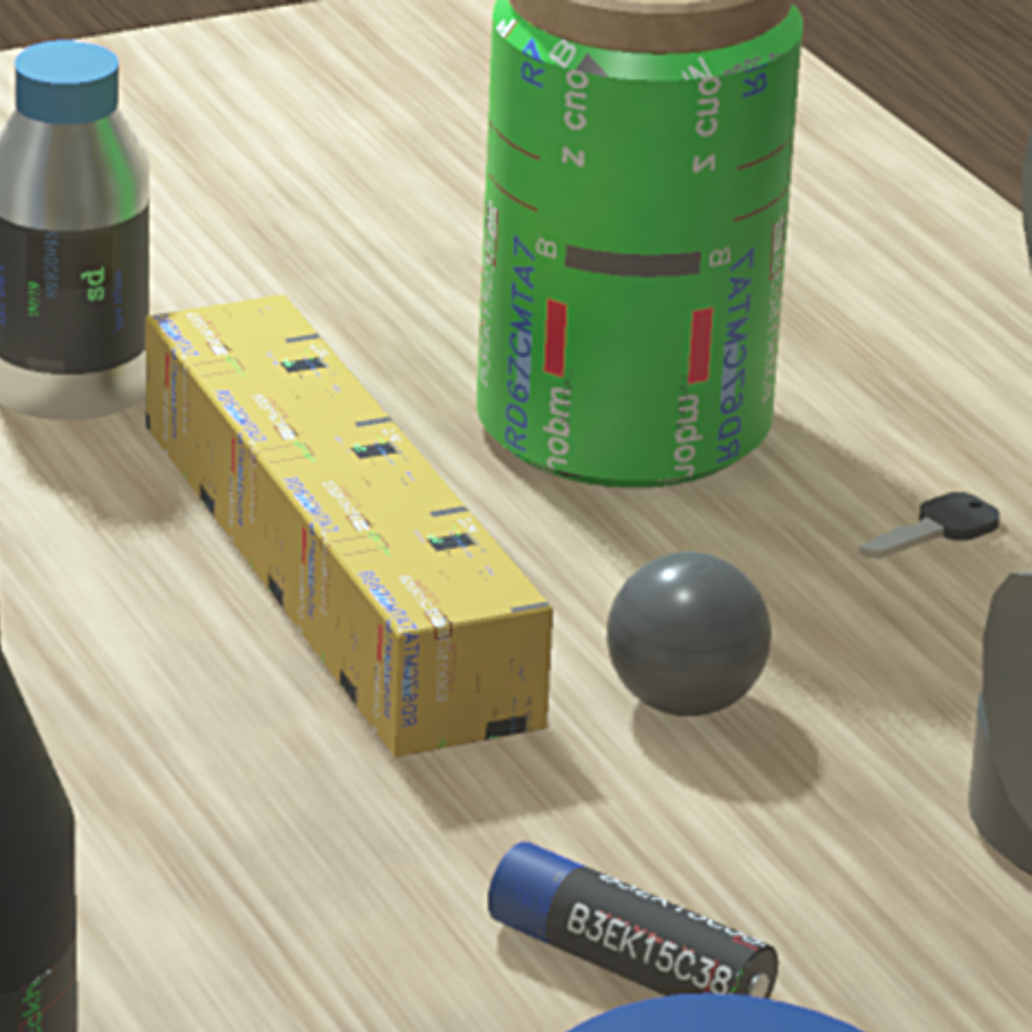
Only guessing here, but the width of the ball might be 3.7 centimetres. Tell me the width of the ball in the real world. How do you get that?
Depth ≈ 118.7 cm
Edge pixels: (607, 633), (770, 633)
Size in the image = 770 − 607 = 163 px
Focal length ≈ 4610 px
Actual size = depth × size in the image ÷ focal length = 118.7 × 163 ÷ 4610 = 4.2 cm
